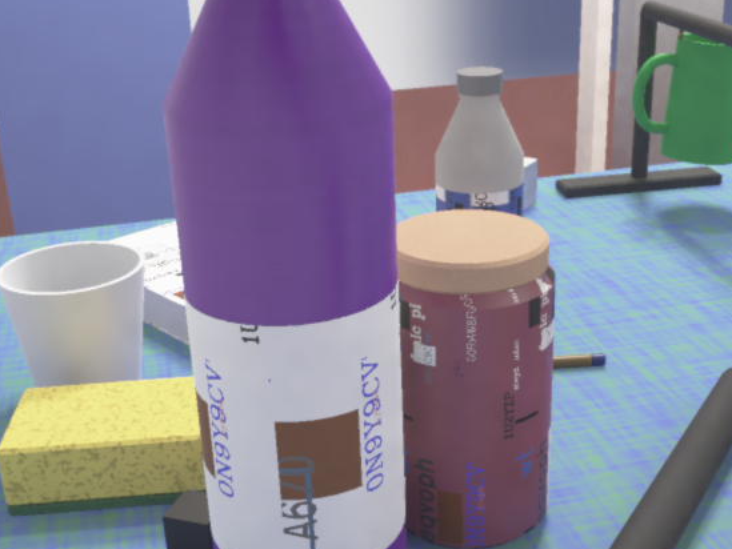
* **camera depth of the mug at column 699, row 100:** 914 millimeters
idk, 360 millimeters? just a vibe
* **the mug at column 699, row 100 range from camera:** 914 millimeters
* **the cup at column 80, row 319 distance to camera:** 621 millimeters
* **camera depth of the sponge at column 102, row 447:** 548 millimeters
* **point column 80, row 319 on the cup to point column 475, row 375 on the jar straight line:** 262 millimeters
